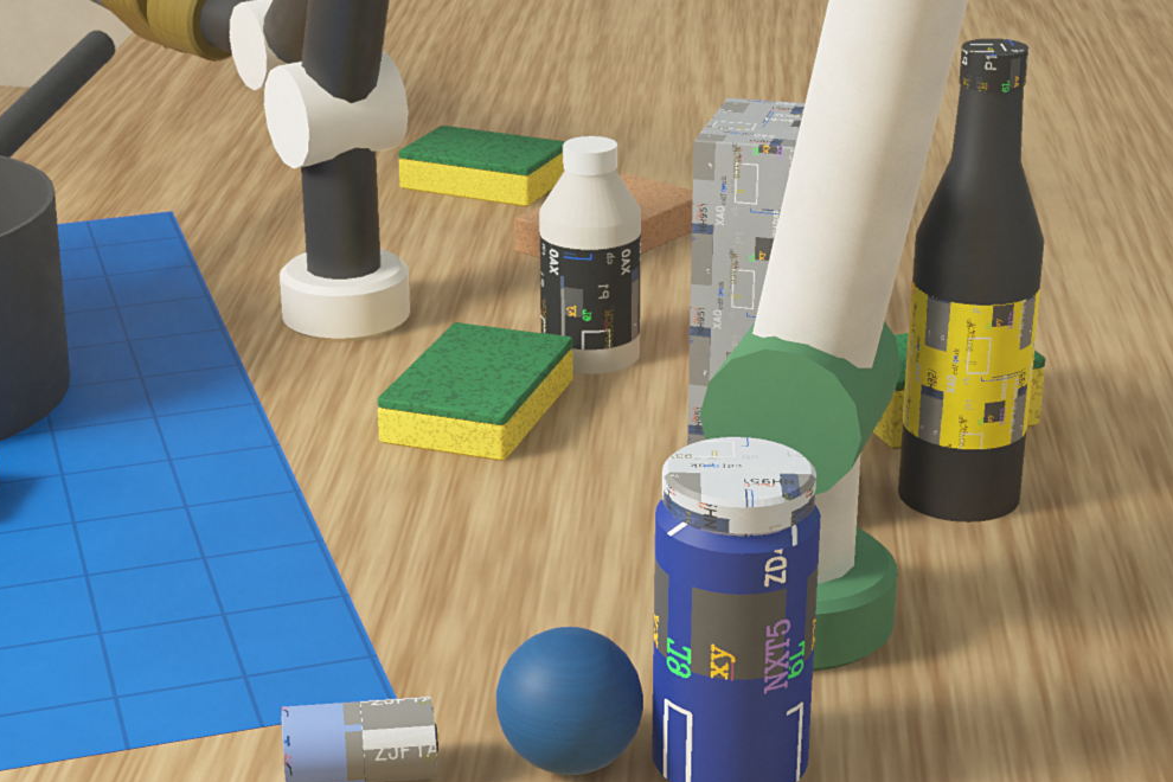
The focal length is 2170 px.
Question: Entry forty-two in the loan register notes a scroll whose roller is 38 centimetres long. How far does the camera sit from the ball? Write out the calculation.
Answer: Real size ≈ 5.8 cm
Opposite edges: (497, 700), (642, 700)
Apparent size = 642 - 497 = 145 px
Depth = focal length × real size / apparent size = 2170 × 5.8 / 145 = 86.8 cm
